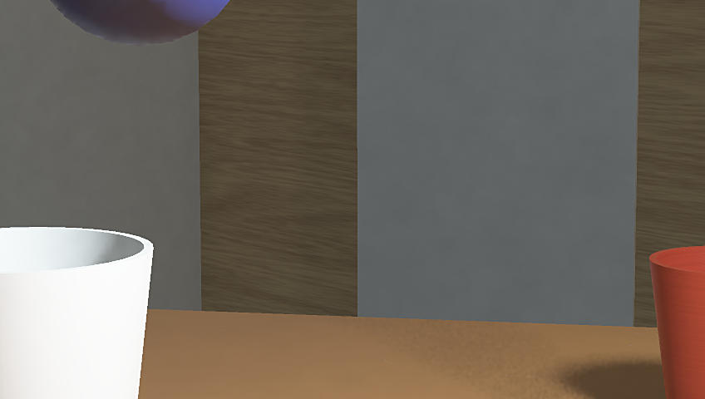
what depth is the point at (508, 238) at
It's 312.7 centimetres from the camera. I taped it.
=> 312.7 centimetres
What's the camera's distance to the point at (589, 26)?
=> 306 centimetres
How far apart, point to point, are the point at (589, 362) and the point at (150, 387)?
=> 21.6 centimetres
